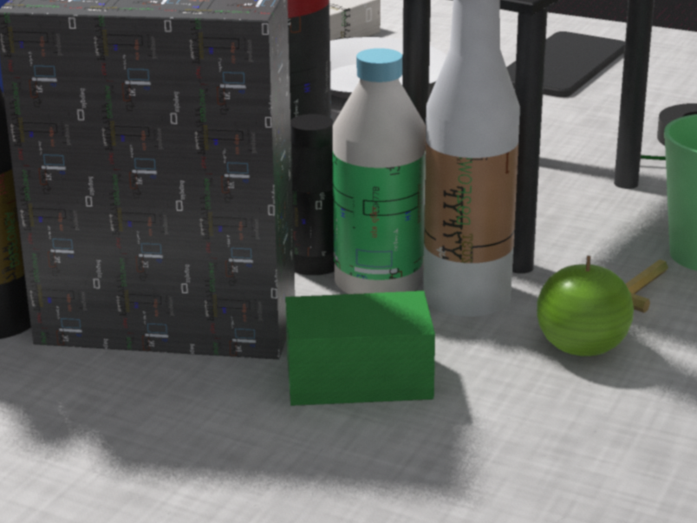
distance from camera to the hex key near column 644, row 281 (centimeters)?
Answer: 102
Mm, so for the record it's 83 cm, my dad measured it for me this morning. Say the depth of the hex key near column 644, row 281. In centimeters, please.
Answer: 83
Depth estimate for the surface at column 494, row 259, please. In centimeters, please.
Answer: 79.4
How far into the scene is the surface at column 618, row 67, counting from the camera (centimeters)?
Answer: 116.1
